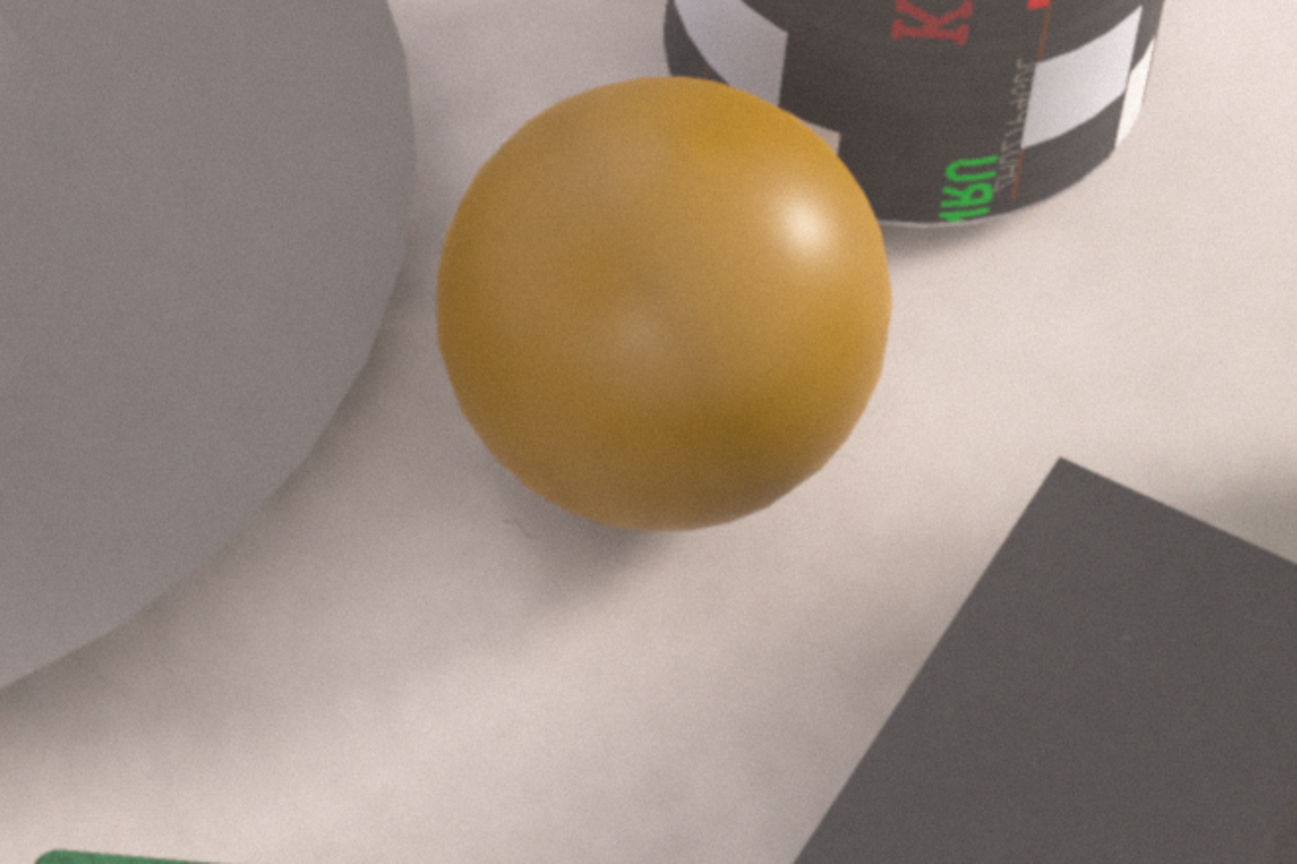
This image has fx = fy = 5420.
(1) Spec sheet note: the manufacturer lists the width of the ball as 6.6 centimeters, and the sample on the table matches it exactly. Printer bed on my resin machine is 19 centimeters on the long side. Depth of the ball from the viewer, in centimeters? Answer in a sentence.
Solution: The ball is at a depth of 77 centimeters.
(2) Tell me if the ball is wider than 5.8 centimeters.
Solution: Yes.
